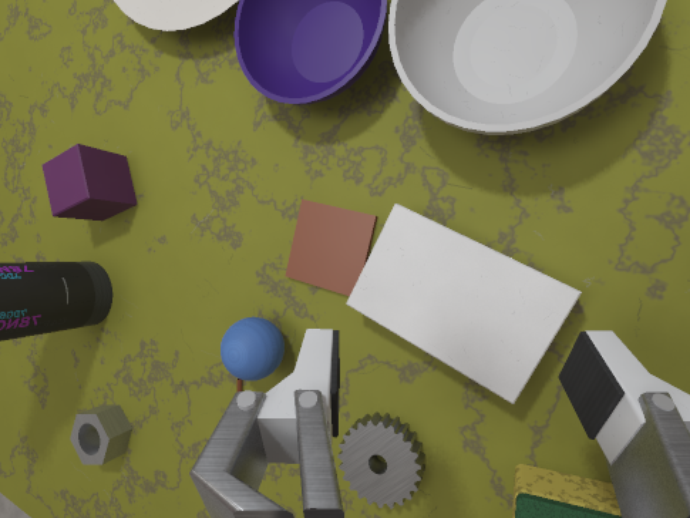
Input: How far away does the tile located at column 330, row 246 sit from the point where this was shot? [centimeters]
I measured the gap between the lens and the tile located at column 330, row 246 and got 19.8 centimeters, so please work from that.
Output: 19.8 centimeters
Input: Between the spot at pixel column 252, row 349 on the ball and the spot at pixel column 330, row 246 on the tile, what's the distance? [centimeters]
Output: Roughly 6.1 centimeters
